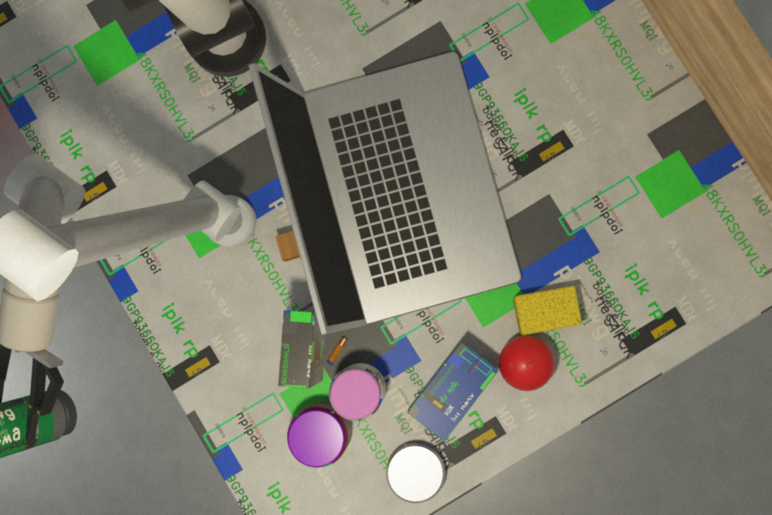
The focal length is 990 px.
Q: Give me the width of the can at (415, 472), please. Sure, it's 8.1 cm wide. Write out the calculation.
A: Real size ≈ 8.1 cm (as stated)
Answer: 8.1 cm
